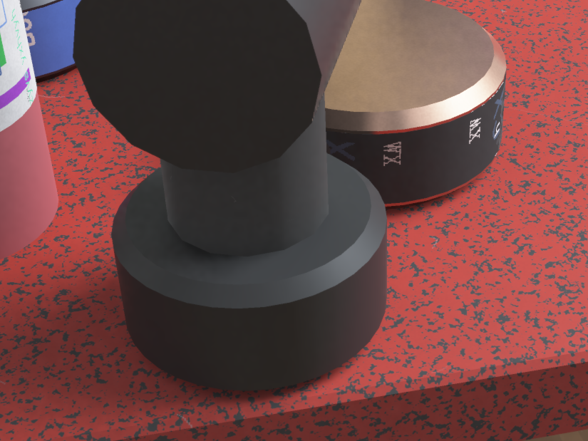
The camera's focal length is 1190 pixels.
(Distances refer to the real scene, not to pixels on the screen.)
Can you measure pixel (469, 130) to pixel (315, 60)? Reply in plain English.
Approximately 0.12 m.

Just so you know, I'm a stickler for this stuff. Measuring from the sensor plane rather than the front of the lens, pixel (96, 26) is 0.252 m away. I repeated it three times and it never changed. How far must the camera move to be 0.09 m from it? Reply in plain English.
It works out to 0.162 m.

